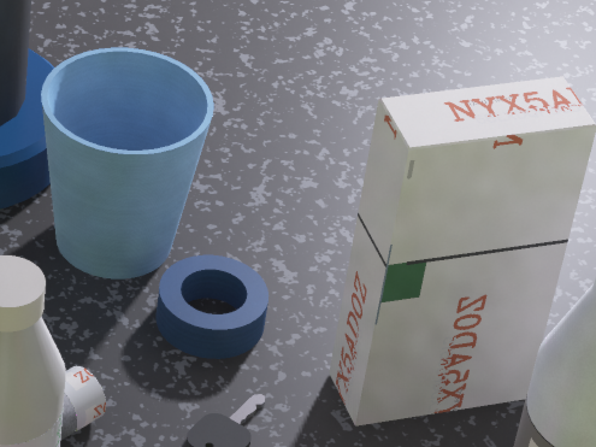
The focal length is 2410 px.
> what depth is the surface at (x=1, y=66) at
117.8cm
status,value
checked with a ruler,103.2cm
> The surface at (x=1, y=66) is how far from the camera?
103.2cm
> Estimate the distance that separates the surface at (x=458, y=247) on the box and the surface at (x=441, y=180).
3.8cm
